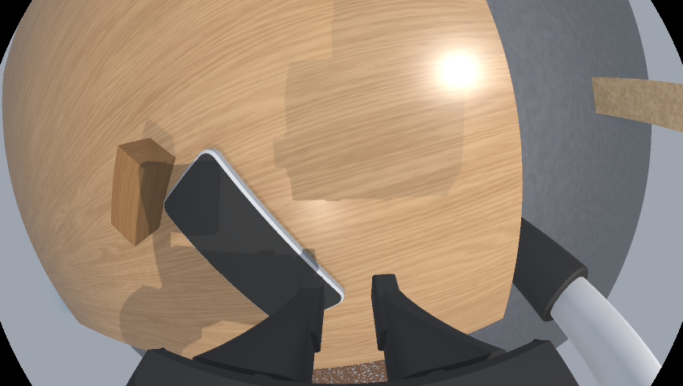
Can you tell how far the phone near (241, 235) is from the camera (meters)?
0.138
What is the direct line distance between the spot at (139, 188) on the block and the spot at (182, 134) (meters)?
0.046
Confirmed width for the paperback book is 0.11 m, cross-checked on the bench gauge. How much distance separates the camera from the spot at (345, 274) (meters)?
0.158
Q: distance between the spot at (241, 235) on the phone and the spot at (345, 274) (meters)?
0.079
